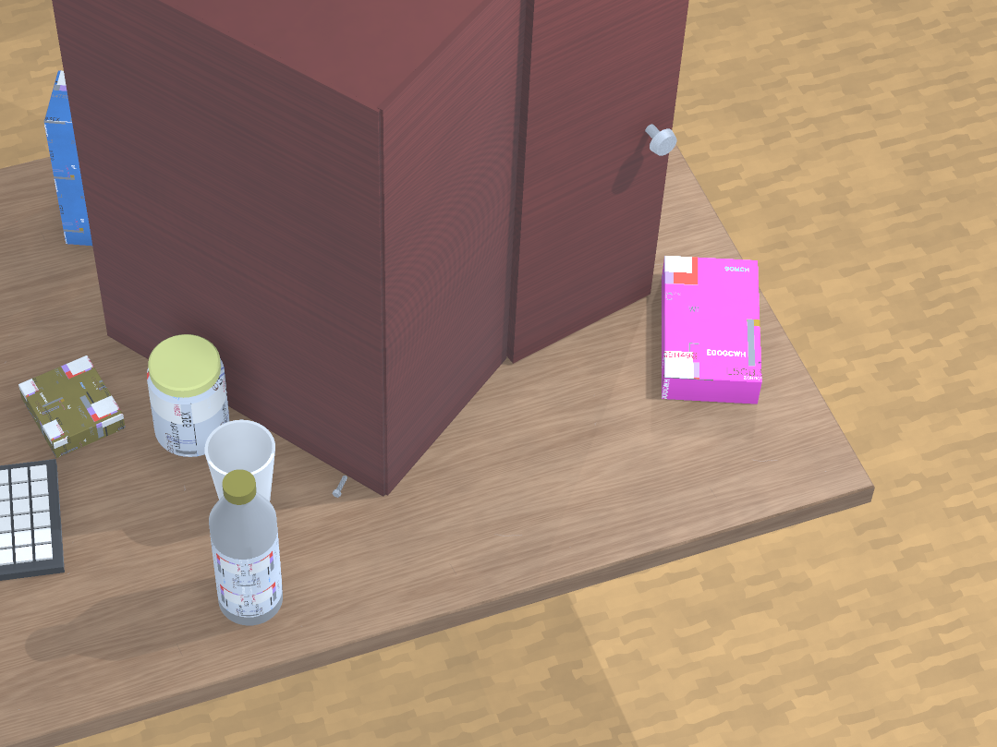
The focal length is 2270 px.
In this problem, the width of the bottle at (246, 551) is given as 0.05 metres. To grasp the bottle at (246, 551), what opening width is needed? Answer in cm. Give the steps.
Actual size = 5.0 cm (as stated)
There's nothing to calculate: the width is 5.0 cm.
